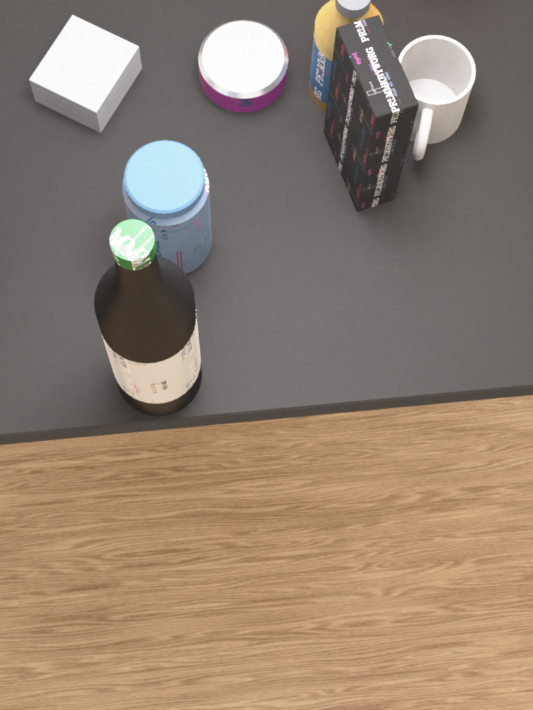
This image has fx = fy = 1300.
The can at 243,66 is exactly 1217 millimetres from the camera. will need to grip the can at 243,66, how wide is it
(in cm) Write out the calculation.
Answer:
Distance from the camera = 121.7 cm (your figure)
Endpoints: (198, 66), (287, 66)
Apparent size = 287 - 198 = 89 px
True size = distance from the camera * apparent size / focal length = 121.7 * 89 / 1300 = 8.3 cm
